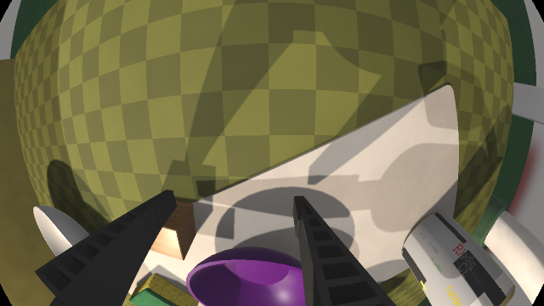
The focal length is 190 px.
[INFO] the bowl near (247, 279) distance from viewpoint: 147 millimetres
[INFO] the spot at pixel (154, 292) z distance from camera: 137 millimetres
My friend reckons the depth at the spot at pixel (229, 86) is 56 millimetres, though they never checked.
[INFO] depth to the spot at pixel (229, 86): 101 millimetres
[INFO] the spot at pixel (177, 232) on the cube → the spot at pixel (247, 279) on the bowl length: 93 millimetres
